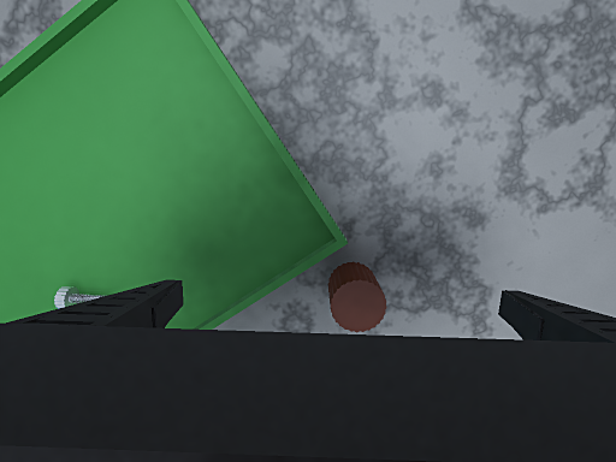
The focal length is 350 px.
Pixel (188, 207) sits 173 mm from the camera.
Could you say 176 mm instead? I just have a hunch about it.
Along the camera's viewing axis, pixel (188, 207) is 173 mm out.
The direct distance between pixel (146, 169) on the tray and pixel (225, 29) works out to 75 mm.
